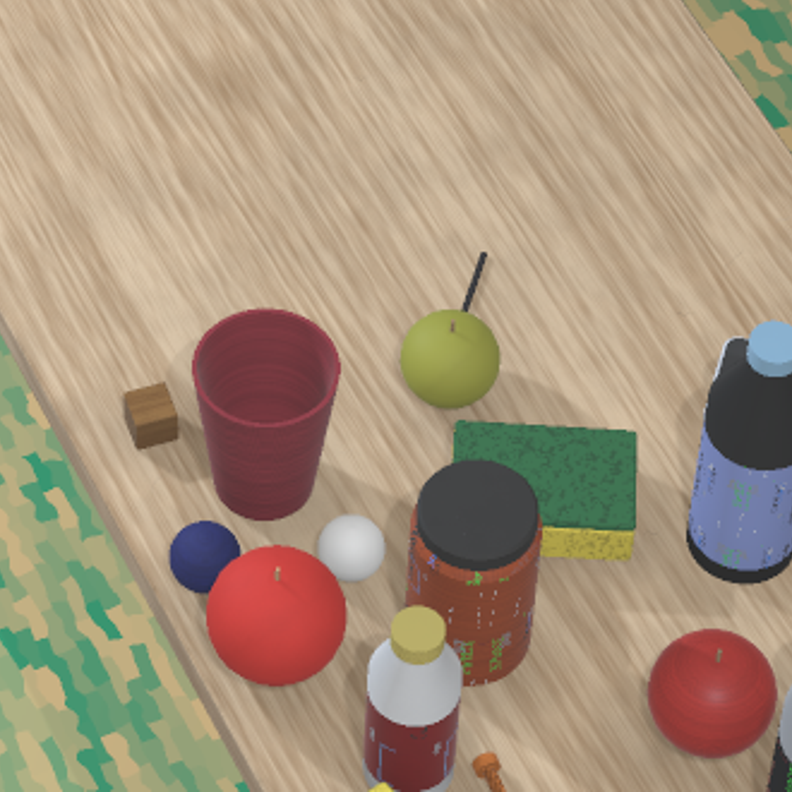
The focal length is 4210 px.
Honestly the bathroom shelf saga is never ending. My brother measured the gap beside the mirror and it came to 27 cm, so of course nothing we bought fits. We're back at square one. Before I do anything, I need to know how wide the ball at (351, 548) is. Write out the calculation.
Distance ≈ 246.9 cm
Endpoints: (328, 523), (374, 569)
Apparent size = √((374 − 328)² + (569 − 523)²) = 65 px
Physical size = distance × apparent size ÷ focal length = 246.9 × 65 ÷ 4210 = 3.8 cm
